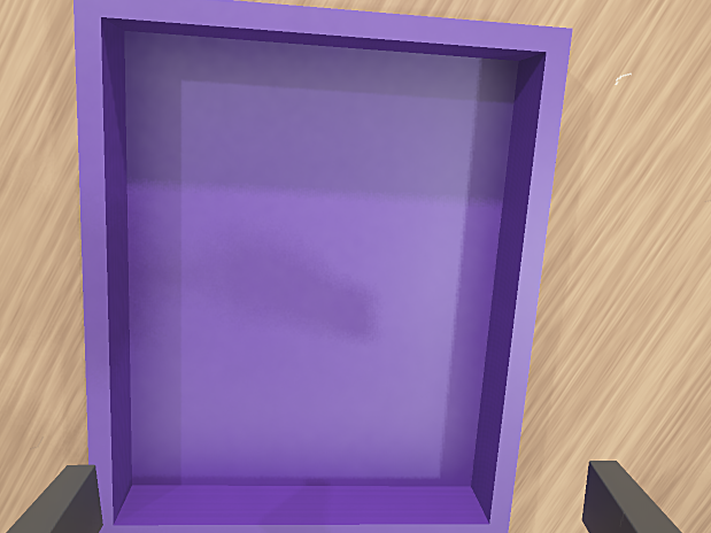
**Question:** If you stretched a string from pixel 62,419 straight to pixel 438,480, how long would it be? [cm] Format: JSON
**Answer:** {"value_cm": 11.5}

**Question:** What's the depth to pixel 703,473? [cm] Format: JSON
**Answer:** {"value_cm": 20.2}

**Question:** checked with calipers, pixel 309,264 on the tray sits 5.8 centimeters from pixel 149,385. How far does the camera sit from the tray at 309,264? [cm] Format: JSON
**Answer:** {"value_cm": 17.1}

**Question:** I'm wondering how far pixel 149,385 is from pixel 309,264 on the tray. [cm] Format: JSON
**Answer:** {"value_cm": 5.8}

